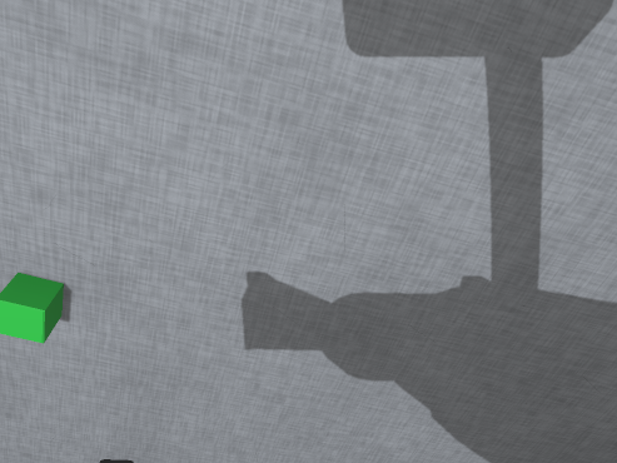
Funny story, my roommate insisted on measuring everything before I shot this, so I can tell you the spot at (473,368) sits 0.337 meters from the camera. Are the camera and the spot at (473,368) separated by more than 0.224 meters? Yep.
